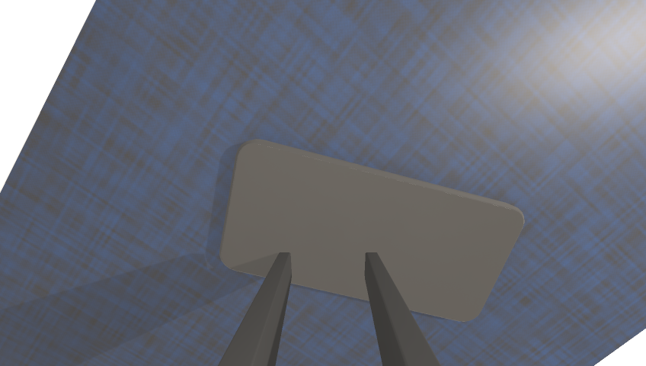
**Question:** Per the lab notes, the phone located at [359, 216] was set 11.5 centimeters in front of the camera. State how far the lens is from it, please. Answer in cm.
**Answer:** 11.5 centimeters.

